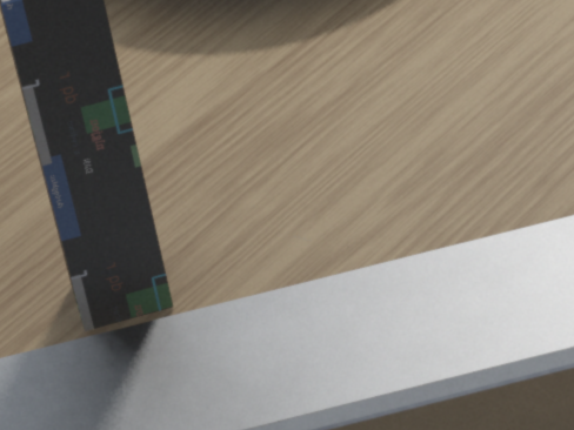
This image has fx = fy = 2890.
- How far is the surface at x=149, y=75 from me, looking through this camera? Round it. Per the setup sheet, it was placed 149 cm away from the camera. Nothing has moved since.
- 149 cm
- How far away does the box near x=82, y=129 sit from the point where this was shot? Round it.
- about 128 cm
